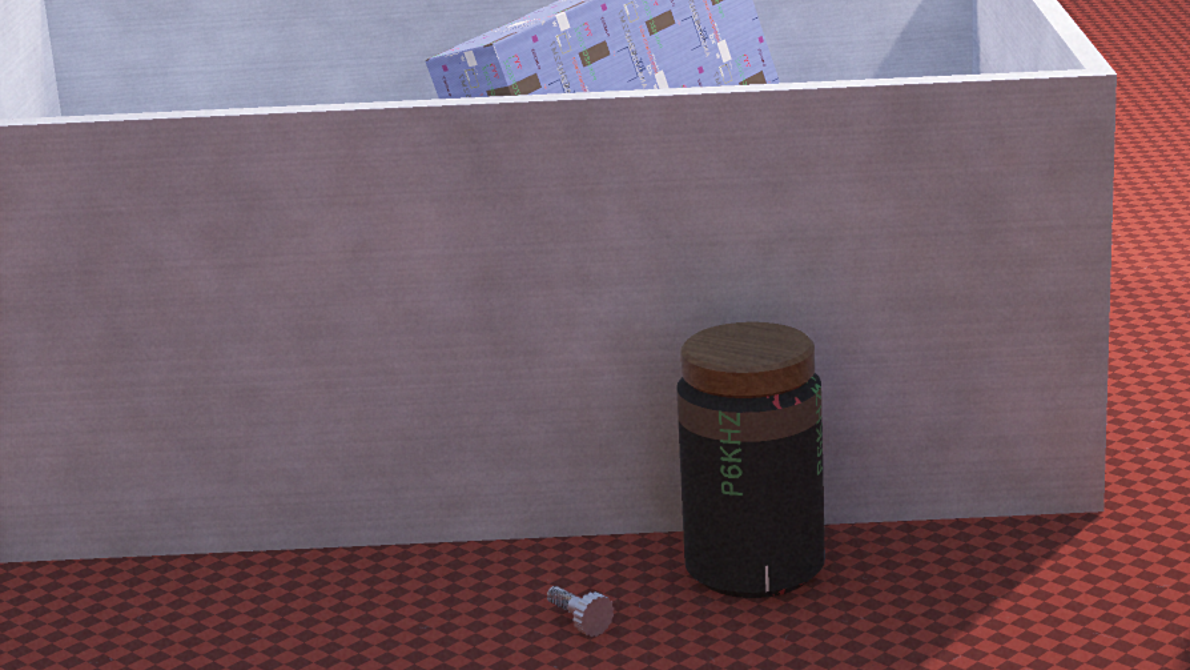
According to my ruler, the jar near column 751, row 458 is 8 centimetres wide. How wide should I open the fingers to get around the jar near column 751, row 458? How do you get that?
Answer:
Actual size = 8.0 cm (as stated)
There's nothing to calculate: the width is 8.0 cm.
